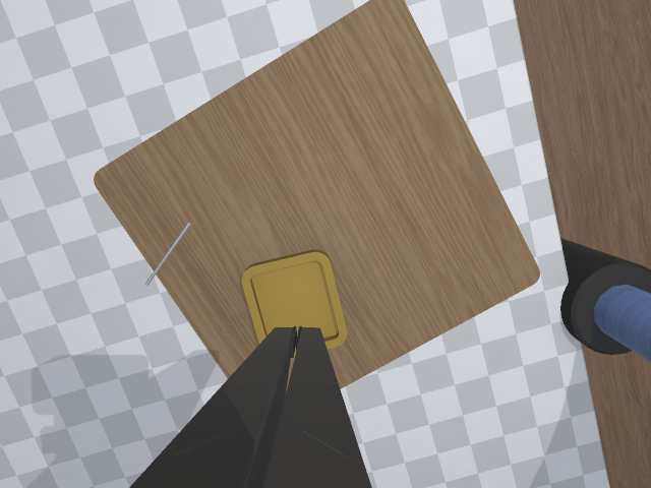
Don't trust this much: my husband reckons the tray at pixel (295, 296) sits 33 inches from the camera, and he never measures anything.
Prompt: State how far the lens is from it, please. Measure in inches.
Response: 16.4 inches

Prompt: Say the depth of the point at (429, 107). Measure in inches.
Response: 15.3 inches

